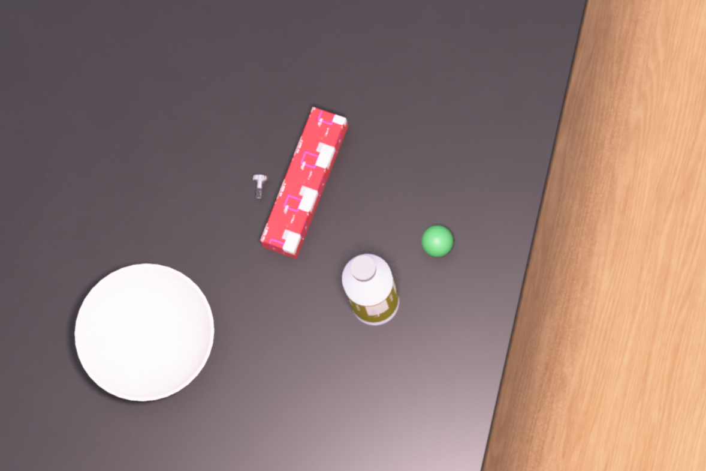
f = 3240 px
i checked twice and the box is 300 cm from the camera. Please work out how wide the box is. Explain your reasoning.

Distance from the camera = 300.0 cm (as stated)
Endpoints: (286, 175), (322, 189)
Size in pixels = sqrt((322 - 286)^2 + (189 - 175)^2) = 39 px
Physical size = distance from the camera * size in pixels / focal length = 300.0 * 39 / 3240 = 3.6 cm
